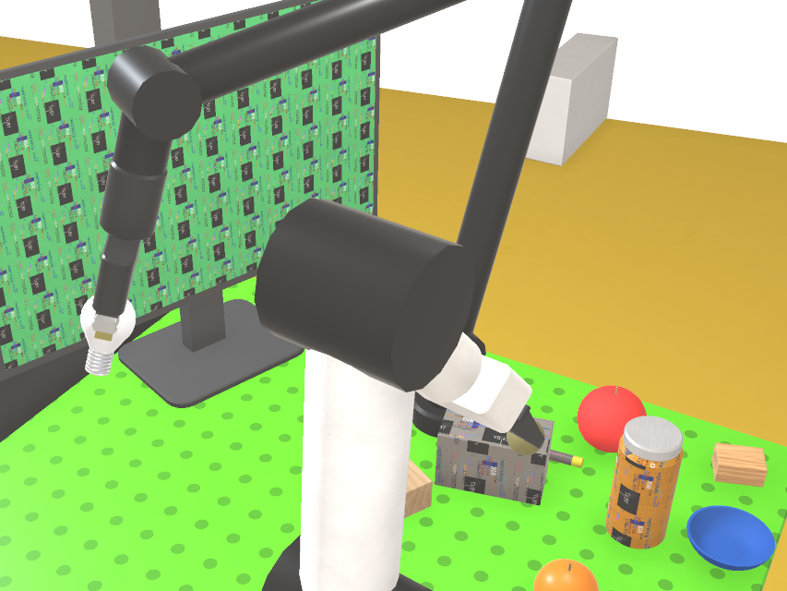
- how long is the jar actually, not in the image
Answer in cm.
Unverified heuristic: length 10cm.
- 15cm
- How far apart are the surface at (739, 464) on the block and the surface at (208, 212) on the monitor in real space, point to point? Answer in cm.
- 71.8cm
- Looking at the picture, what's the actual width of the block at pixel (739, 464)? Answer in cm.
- 6.1cm
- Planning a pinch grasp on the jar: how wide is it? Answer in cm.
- 6.3cm
